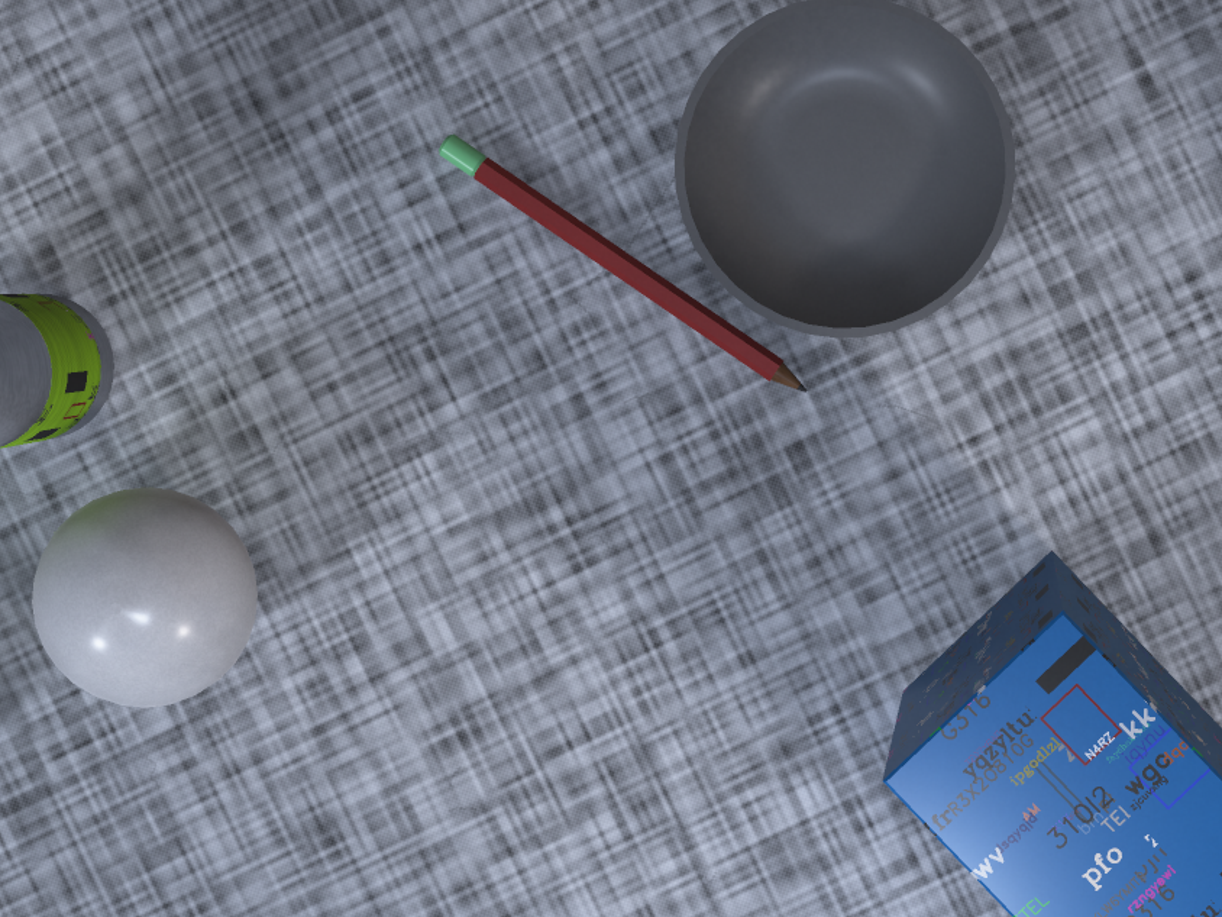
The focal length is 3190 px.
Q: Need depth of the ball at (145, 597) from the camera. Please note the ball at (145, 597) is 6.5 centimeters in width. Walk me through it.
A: Real span = 6.5 cm (given)
Endpoints: (66, 676), (222, 519)
Apparent span = √((222 - 66)² + (676 - 519)²) = 221 px
Distance from the camera = focal length · real span / apparent span = 3190 · 6.5 / 221 = 93.8 cm
